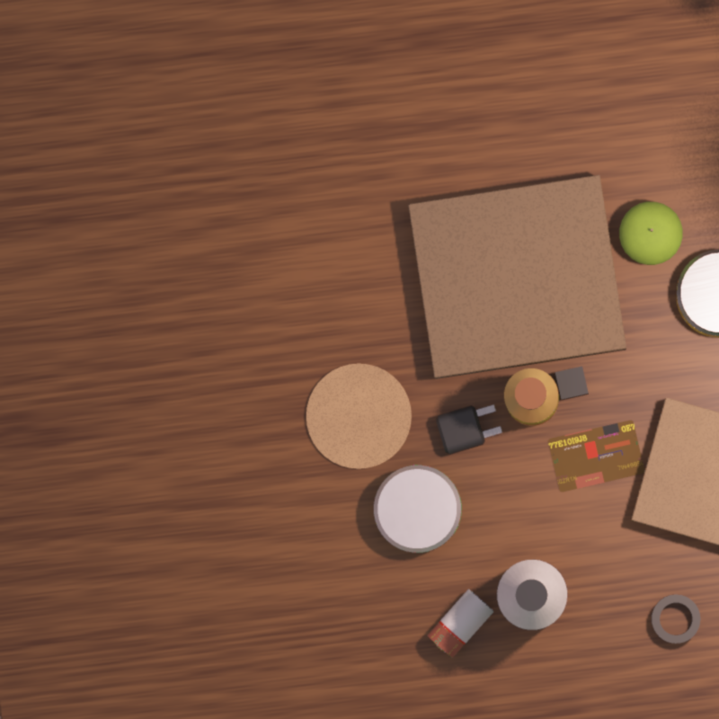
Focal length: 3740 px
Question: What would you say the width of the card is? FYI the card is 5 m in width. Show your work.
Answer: 5 m can't be right, so I'll go by the picture.
Depth ≈ 367.4 cm
Edge pixels: (590, 430), (602, 481)
Apparent span = sqrt((602 - 590)^2 + (481 - 430)^2) = 52 px
Real span = depth * apparent span / focal length = 367.4 * 52 / 3740 = 5.1 cm
